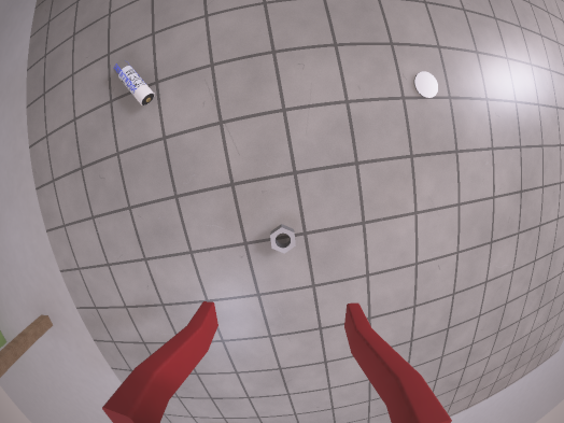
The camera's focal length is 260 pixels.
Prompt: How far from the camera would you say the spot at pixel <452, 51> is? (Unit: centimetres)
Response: 17.3 centimeters

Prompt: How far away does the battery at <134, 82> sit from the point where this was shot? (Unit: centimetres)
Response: 17.1 centimeters

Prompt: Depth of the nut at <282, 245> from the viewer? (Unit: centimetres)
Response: 21 centimeters

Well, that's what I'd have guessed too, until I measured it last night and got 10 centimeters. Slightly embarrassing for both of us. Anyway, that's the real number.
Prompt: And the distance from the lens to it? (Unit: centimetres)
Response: 10 centimeters

